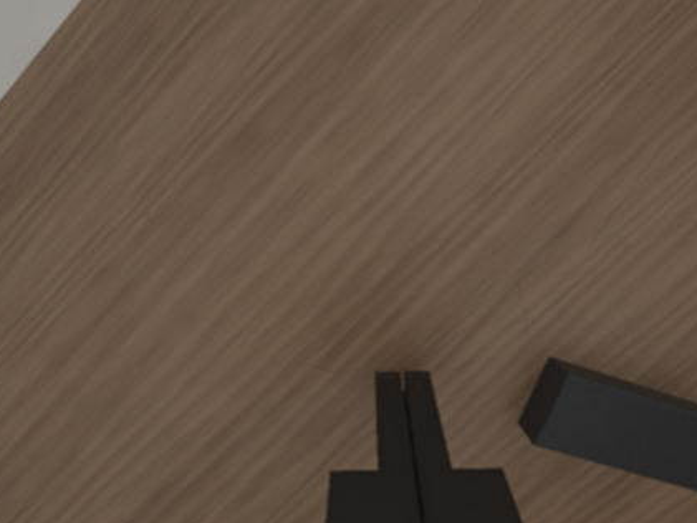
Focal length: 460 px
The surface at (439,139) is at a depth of 13.2 cm.
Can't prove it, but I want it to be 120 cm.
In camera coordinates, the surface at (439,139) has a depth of 13.2 cm.
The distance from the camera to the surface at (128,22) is 12.3 cm.
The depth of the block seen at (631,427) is 14 cm.
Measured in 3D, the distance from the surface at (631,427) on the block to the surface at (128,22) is 18.6 cm.
